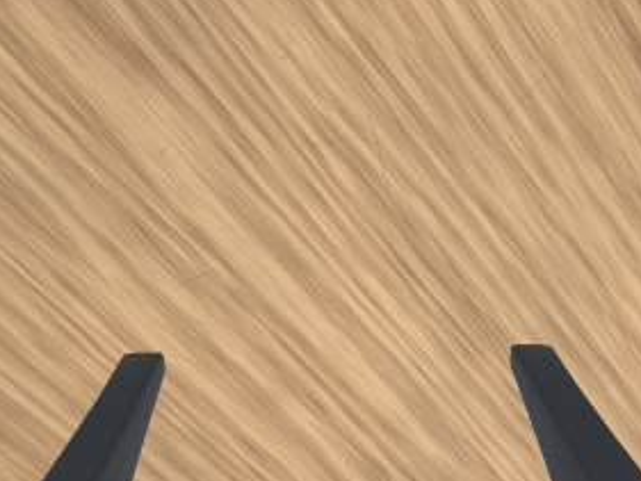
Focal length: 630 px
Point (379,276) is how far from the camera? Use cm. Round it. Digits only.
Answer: 19
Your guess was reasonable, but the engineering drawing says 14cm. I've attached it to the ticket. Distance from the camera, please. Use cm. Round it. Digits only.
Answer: 14
